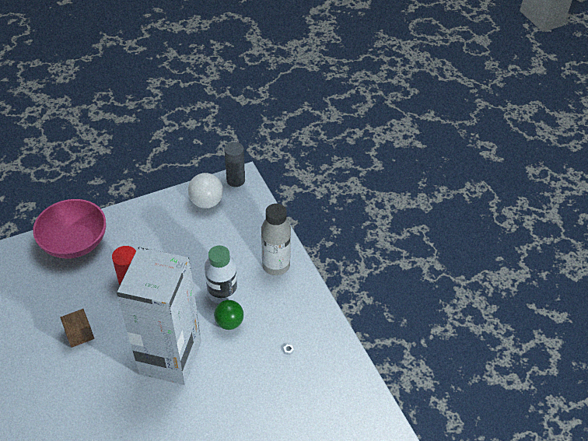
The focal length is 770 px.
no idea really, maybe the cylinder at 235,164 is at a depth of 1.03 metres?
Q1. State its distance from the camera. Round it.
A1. Around 1.25 metres.

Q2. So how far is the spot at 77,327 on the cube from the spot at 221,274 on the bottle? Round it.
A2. Around 0.21 metres.

